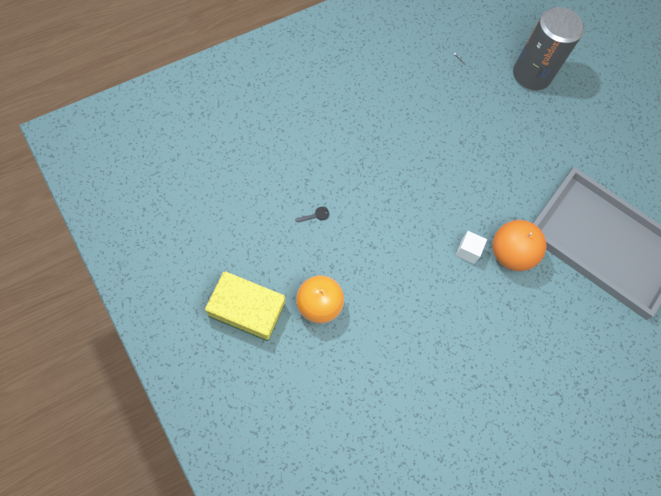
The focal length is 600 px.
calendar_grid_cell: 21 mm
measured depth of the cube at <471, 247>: 837 mm
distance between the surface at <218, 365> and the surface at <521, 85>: 648 mm
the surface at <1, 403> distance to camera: 1533 mm
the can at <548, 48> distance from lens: 888 mm
